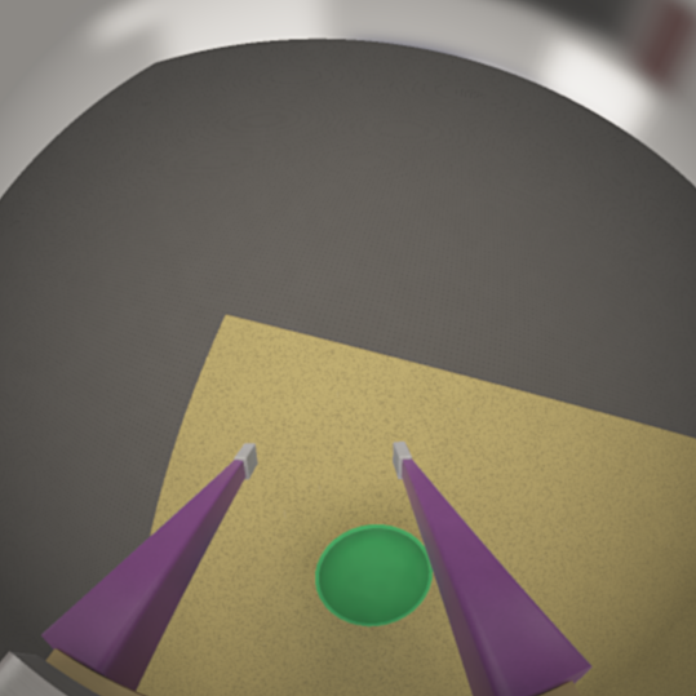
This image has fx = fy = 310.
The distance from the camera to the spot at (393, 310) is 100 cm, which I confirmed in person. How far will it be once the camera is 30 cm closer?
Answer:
70 cm
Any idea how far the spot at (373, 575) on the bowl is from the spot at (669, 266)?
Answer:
roughly 245 cm
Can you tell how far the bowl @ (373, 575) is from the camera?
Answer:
roughly 20 cm
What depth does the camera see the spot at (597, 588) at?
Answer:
roughly 18 cm
